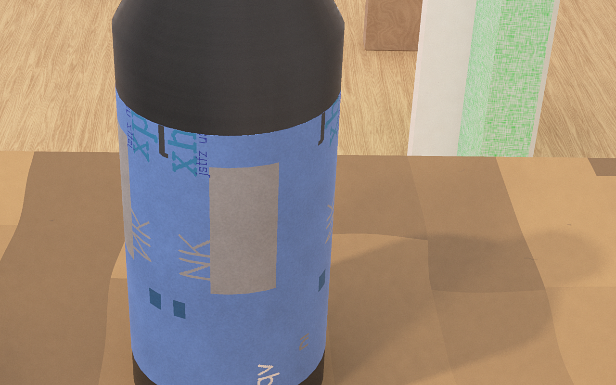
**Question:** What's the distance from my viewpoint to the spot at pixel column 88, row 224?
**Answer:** Somewhere near 18.8 inches.

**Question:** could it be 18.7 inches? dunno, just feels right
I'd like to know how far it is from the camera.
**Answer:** 18.8 inches or so.

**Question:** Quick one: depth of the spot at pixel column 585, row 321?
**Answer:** It's about 17.1 inches away.

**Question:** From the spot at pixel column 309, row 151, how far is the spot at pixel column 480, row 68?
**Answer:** Approximately 56 inches.

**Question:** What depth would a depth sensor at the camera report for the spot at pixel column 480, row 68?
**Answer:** It's 67.4 inches away.

